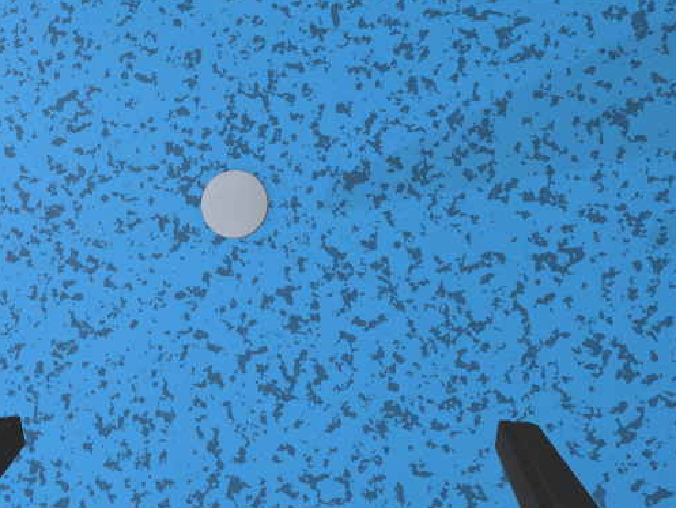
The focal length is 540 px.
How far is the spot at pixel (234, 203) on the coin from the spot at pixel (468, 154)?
0.072 m

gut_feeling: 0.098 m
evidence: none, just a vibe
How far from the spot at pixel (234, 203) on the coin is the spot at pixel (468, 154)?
0.072 m

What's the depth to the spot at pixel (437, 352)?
0.159 m

